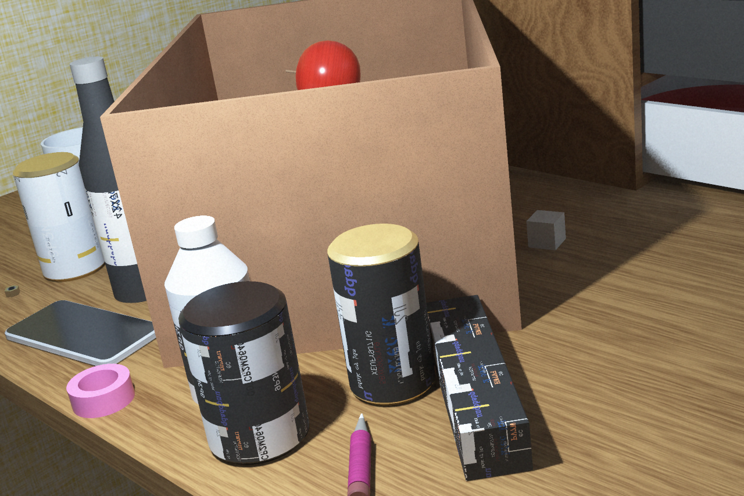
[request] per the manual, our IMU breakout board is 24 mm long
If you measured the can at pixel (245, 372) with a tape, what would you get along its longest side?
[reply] approx. 126 mm
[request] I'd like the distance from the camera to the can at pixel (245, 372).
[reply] approx. 652 mm
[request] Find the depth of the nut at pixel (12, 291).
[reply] approx. 1003 mm
